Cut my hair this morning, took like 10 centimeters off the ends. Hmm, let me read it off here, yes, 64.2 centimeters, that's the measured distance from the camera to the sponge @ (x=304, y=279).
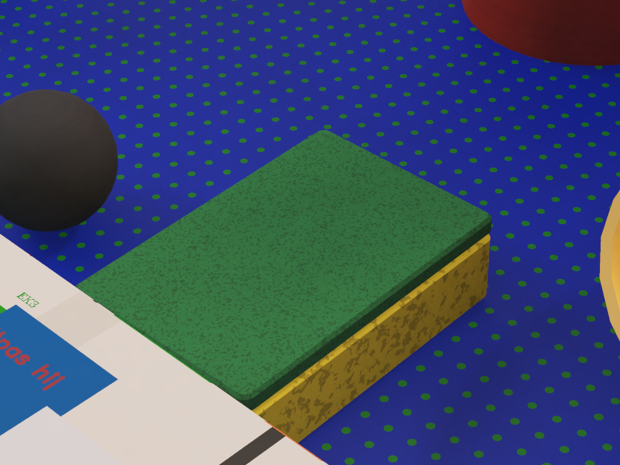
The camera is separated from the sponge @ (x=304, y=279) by 64.2 centimeters.
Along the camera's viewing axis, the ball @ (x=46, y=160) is 69.5 centimeters out.
